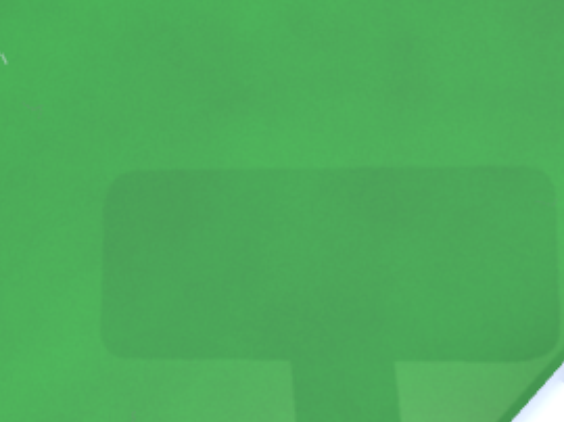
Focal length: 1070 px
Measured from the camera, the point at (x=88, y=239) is 7.8 in away.
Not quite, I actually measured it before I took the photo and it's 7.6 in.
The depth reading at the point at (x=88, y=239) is 7.6 in.
